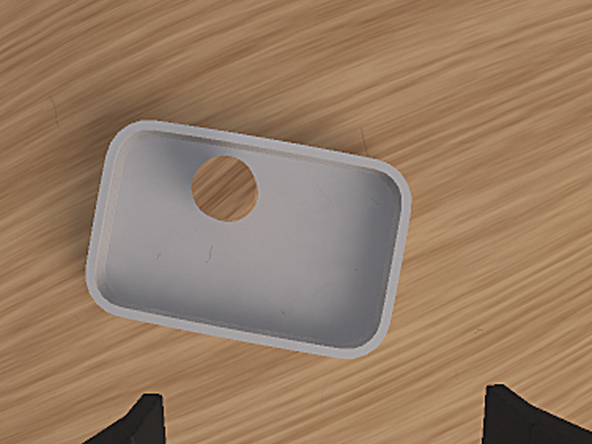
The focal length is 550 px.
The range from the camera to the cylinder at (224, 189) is 245 millimeters.
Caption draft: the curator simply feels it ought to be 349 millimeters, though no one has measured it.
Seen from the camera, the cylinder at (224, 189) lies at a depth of 245 millimeters.
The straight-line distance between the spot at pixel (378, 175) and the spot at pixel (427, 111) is 46 millimeters.
